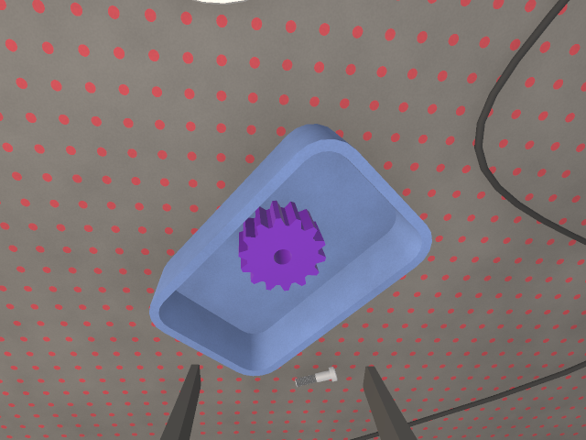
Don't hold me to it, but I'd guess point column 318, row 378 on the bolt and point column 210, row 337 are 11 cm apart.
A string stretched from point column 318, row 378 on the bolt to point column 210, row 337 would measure 9.4 cm.
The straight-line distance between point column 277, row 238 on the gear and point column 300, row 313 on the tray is 6.3 cm.
